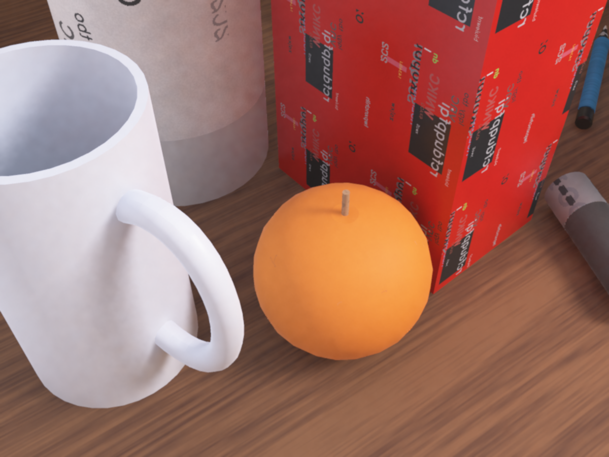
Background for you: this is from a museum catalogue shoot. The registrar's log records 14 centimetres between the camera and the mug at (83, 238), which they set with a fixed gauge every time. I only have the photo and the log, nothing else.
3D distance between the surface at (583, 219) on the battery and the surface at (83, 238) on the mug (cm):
16
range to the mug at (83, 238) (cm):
14
